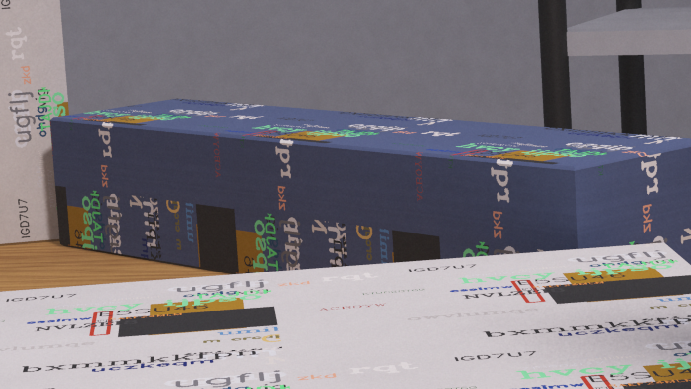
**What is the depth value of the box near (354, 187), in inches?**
23.1 in

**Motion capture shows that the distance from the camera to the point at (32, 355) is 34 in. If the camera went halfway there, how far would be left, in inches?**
17 in

